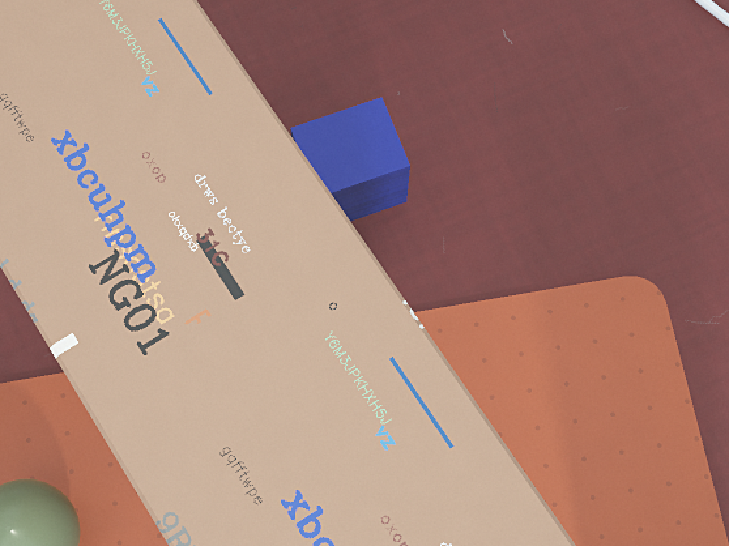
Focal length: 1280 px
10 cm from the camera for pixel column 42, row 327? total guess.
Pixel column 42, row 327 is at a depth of 22 cm.
